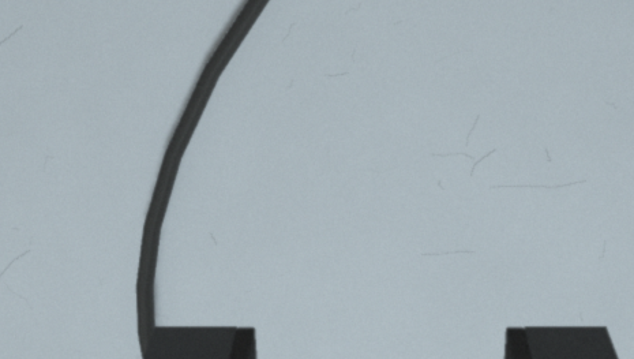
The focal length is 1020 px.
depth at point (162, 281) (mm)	236
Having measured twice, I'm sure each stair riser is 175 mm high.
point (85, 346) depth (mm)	240
